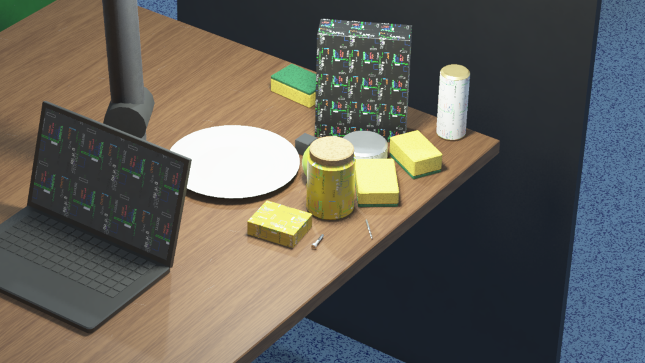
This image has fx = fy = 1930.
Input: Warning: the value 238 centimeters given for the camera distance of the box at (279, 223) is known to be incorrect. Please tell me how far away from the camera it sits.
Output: ~323 centimeters
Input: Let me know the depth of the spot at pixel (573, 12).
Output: ~370 centimeters
